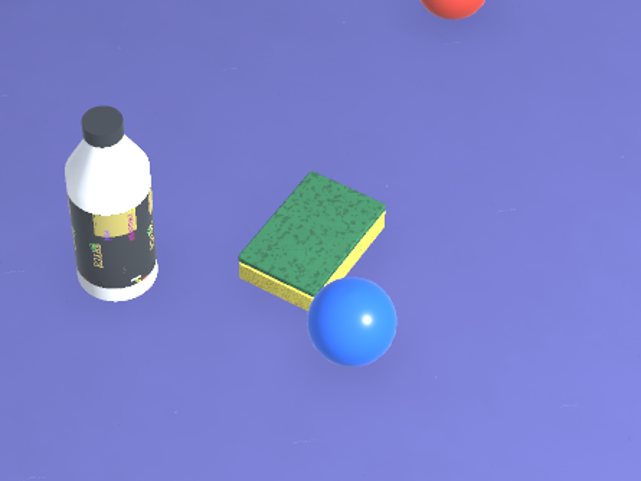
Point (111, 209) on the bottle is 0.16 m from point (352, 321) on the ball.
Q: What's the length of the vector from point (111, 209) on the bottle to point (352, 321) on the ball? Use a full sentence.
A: The direct distance between point (111, 209) on the bottle and point (352, 321) on the ball works out to 0.16 m.
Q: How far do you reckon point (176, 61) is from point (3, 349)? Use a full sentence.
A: The Euclidean distance from point (176, 61) to point (3, 349) measures 0.27 m.
